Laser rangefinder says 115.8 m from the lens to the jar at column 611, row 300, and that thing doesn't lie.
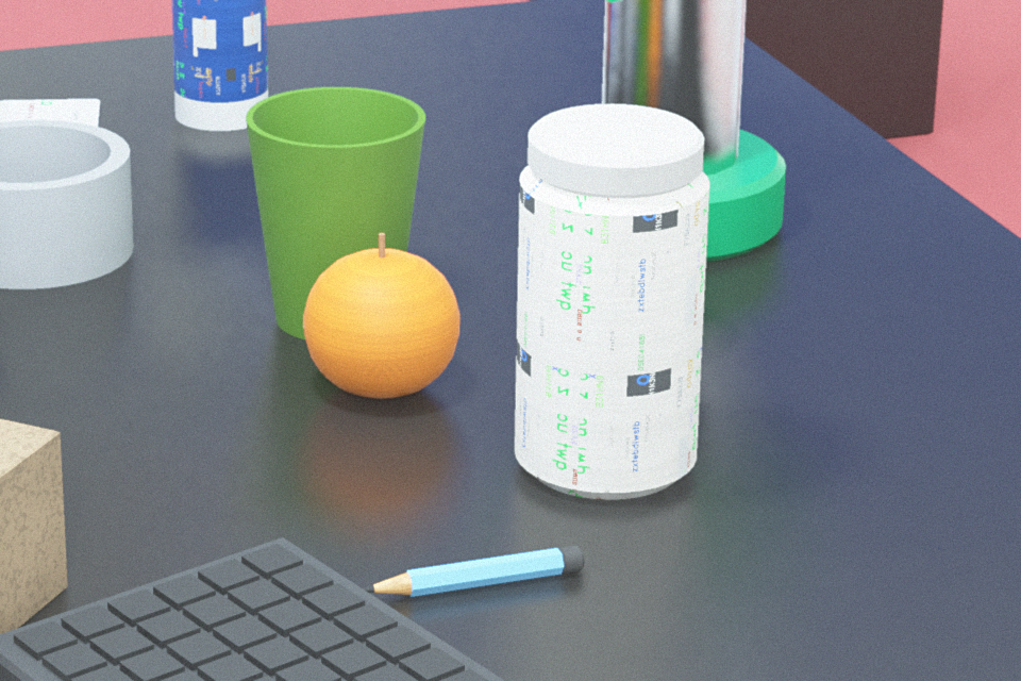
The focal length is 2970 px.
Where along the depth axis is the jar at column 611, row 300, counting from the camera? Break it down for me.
115.8 m can't be right, so I'll go by the picture.
Physical size: about 15.3 cm
Edge pixels: (603, 498), (617, 104)
Size in the image = sqrt((617 - 603)^2 + (498 - 104)^2) = 394 px
Distance = focal length * physical size / size in the image = 2970 * 15.3 / 394 = 115.3 cm
